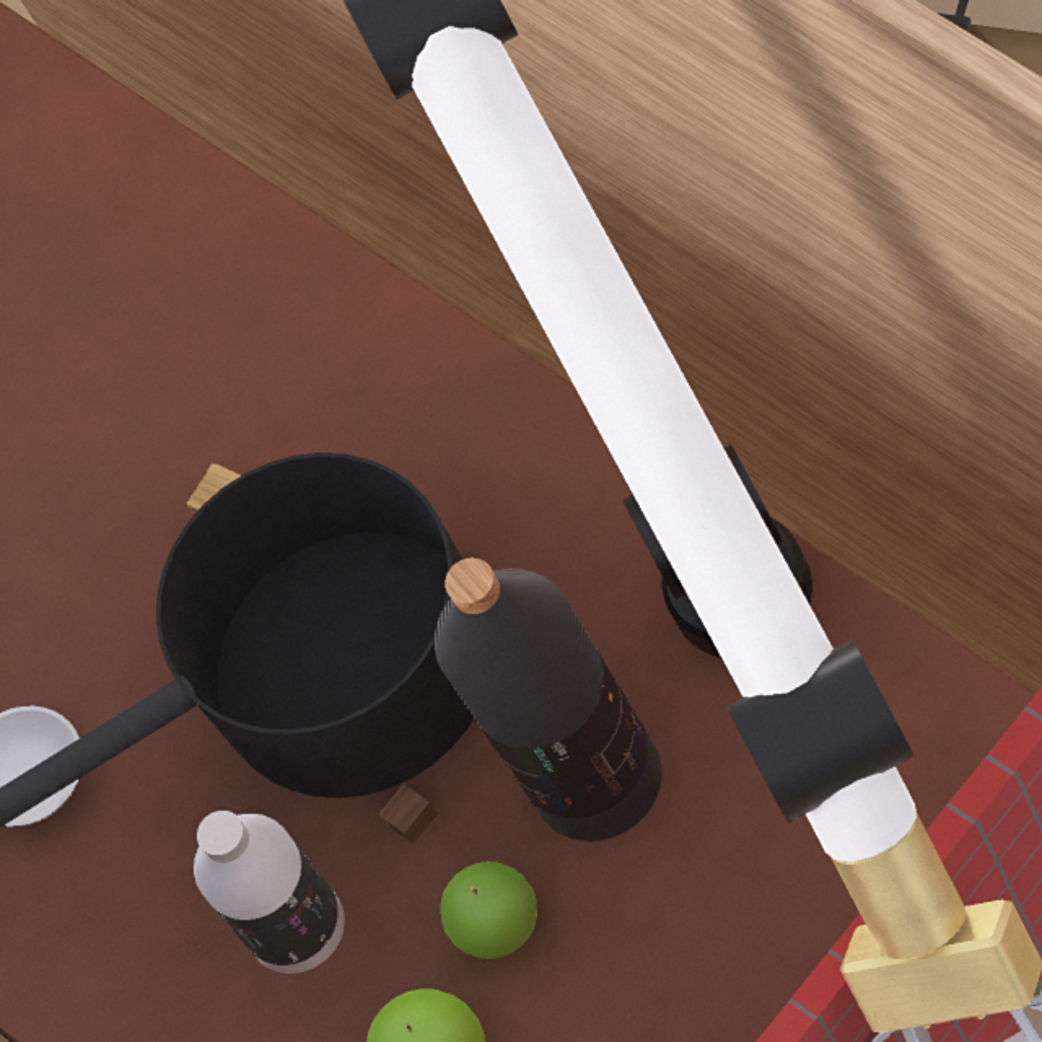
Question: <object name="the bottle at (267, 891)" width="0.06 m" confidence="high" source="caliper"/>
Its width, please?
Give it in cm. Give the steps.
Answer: Real size ≈ 6.0 cm (given)
No estimate is needed, so the answer is 6.0 cm.
